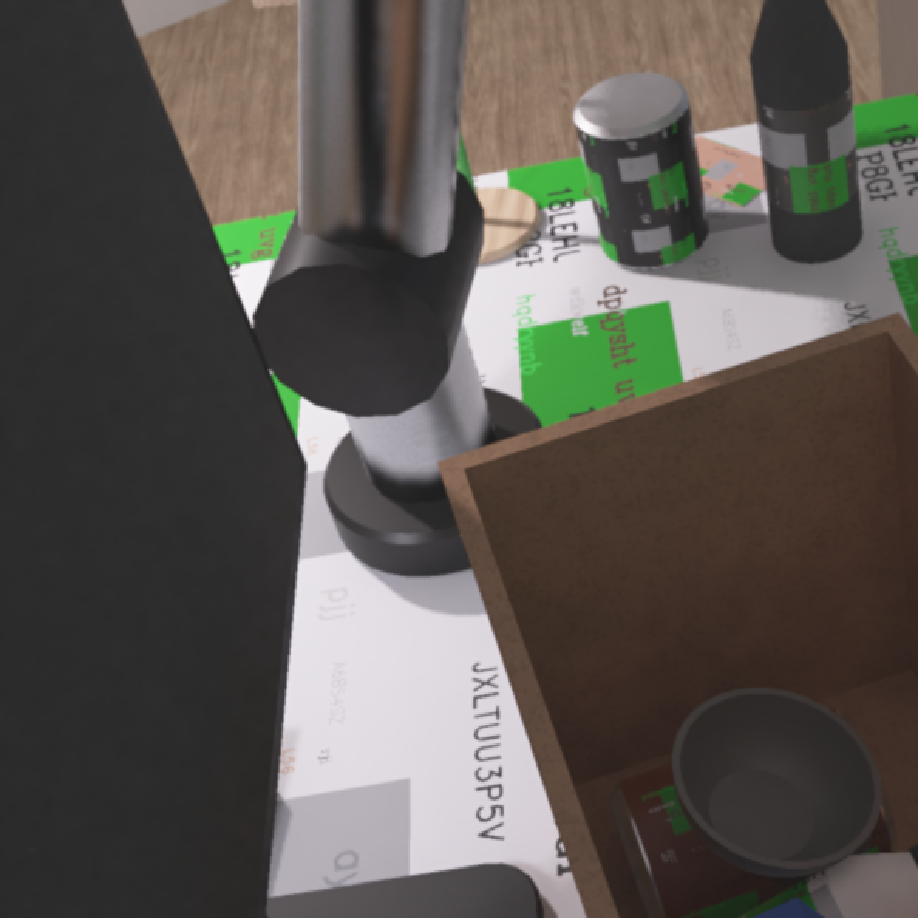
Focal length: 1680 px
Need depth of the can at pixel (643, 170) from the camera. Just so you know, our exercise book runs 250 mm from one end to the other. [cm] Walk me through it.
Actual size ≈ 12.7 cm
Edge pixels: (624, 74), (663, 268)
Size in pixels = √((663 − 624)² + (268 − 74)²) = 198 px
Depth = focal length × actual size / size in pixels = 1680 × 12.7 / 198 = 107.8 cm
